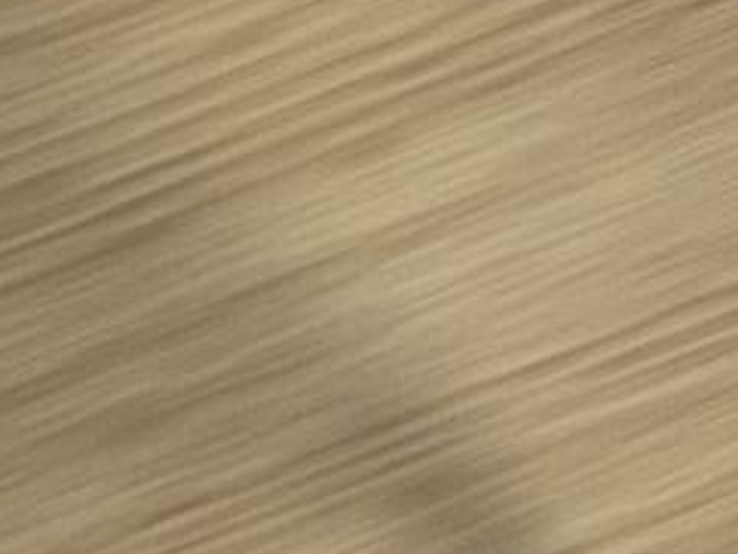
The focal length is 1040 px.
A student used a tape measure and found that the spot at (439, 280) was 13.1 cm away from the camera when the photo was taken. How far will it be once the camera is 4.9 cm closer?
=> 8.2 cm
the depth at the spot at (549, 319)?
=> 13.2 cm
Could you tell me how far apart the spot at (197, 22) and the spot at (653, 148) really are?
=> 6 cm
